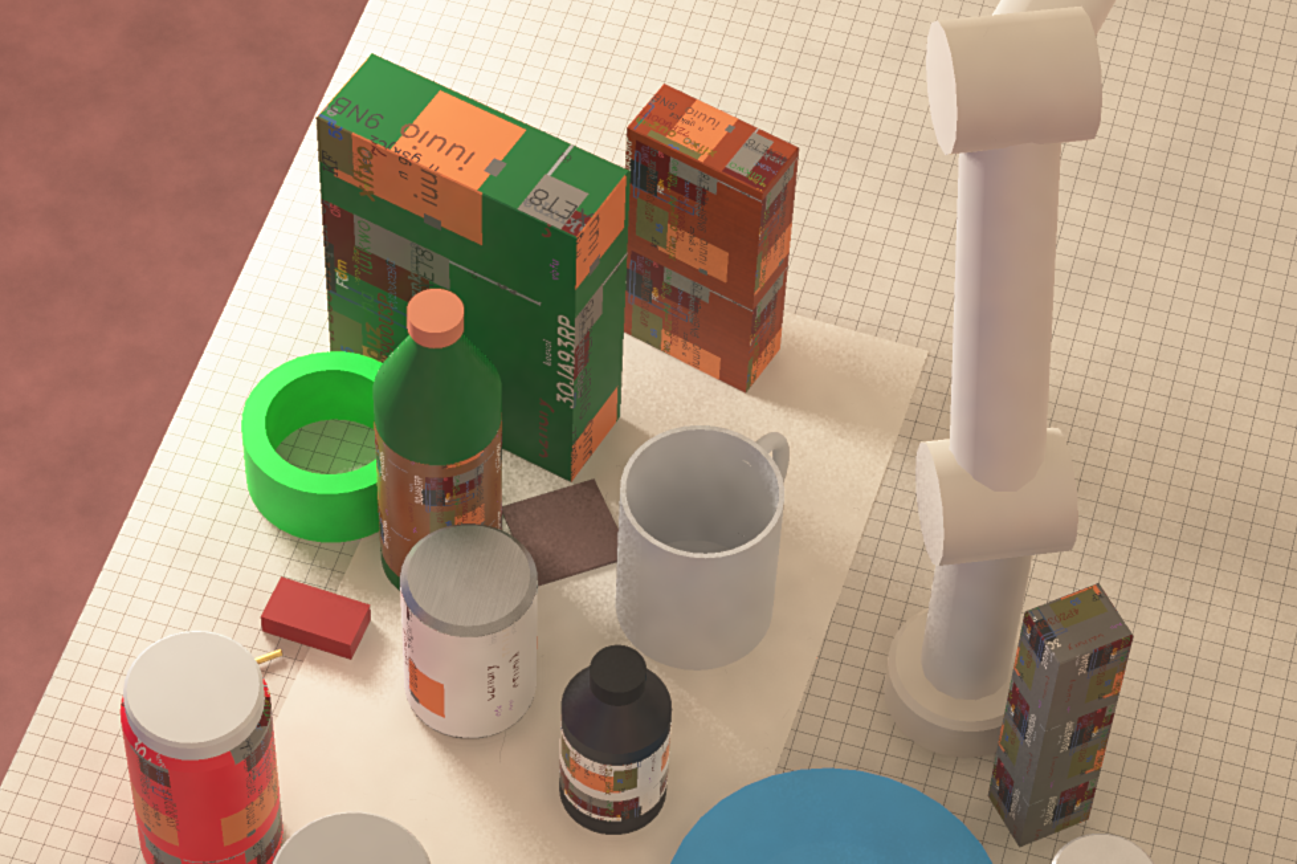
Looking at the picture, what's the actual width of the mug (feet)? 0.3 ft
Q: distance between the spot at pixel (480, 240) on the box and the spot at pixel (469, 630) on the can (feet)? 0.7 ft
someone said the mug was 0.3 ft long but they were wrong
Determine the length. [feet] 0.5 ft
